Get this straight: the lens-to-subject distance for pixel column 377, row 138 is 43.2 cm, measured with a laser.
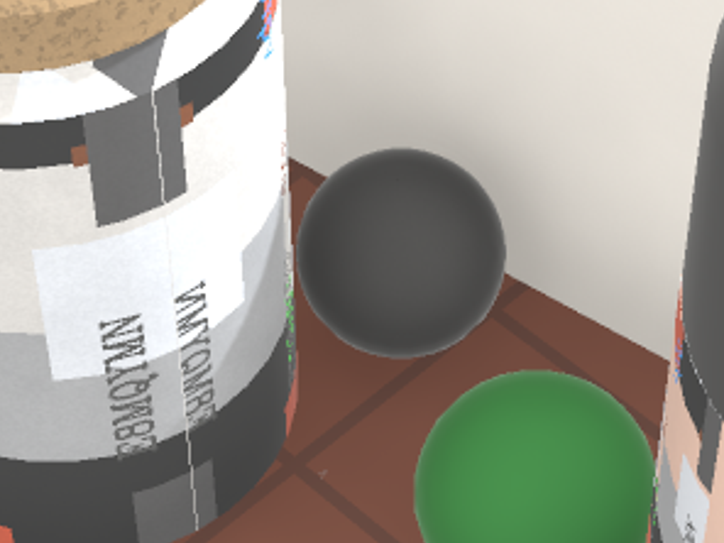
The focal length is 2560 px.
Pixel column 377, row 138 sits 43.2 cm from the camera.
